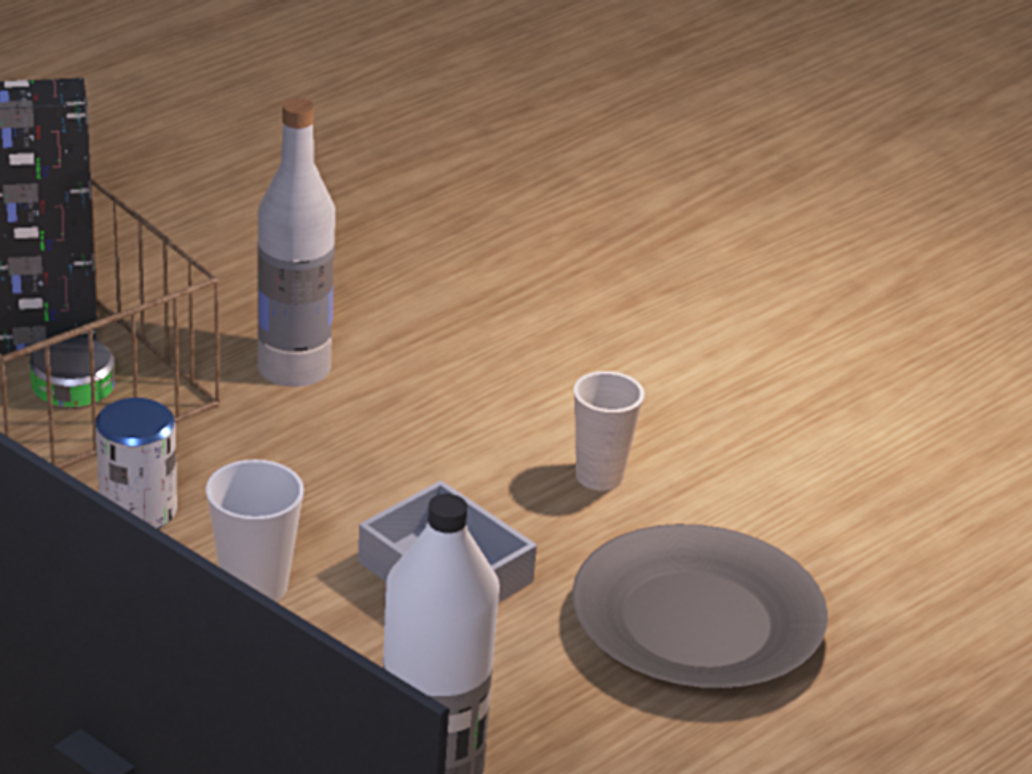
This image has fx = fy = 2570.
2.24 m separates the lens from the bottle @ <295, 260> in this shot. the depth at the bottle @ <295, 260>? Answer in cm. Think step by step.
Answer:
Depth ≈ 224.0 cm, as given
Answer: 224.0 cm
